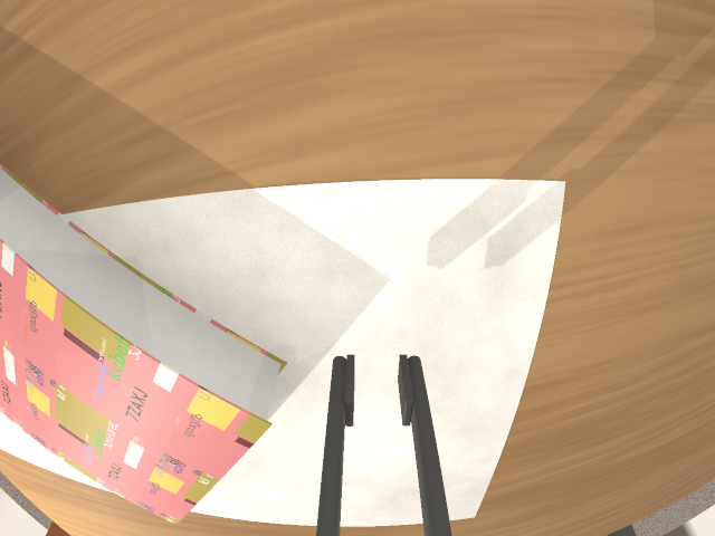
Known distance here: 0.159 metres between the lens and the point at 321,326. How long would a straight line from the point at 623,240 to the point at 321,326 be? 0.148 metres.
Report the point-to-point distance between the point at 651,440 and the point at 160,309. 0.367 metres.
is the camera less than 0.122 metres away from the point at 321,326 No.
